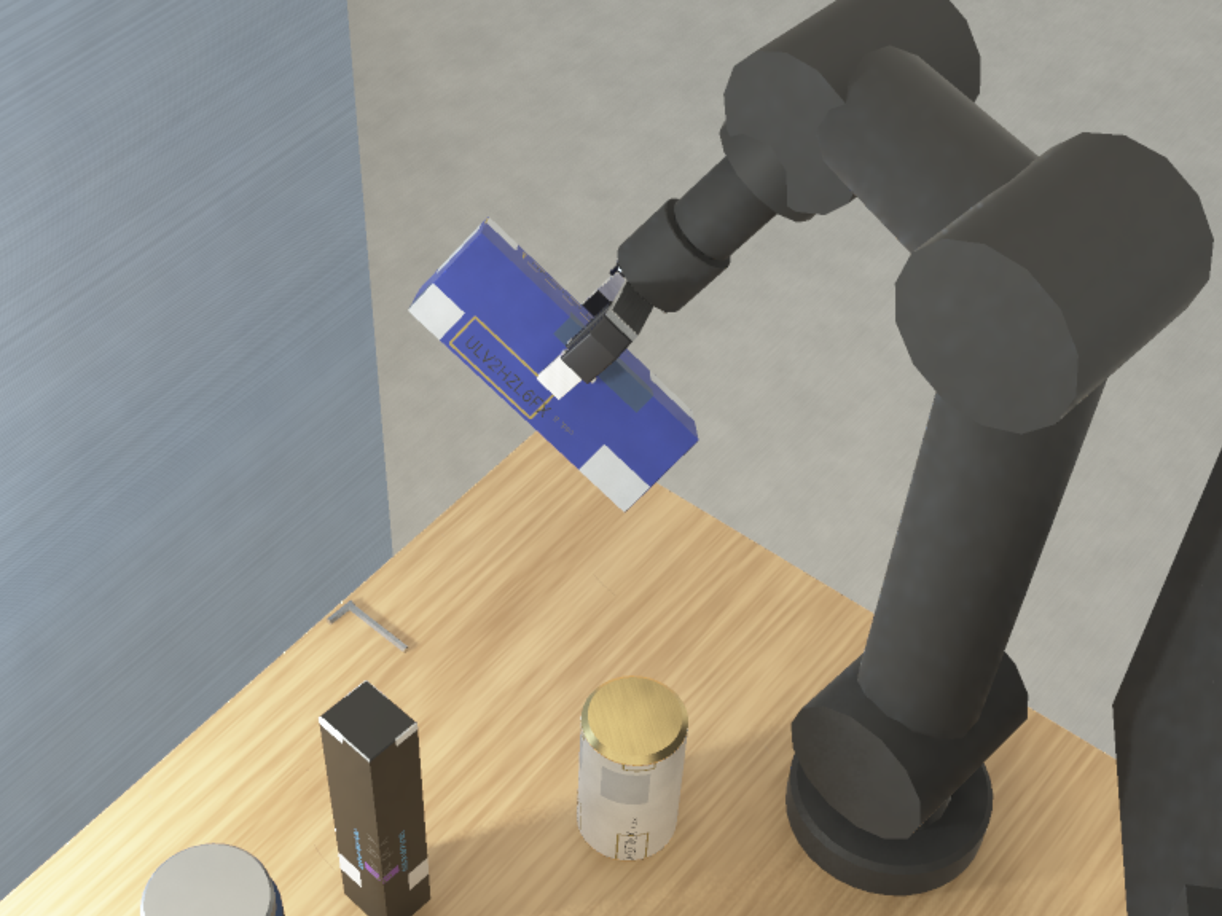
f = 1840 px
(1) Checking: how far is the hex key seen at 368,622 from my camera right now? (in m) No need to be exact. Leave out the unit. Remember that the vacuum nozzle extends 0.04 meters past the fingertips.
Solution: 1.32
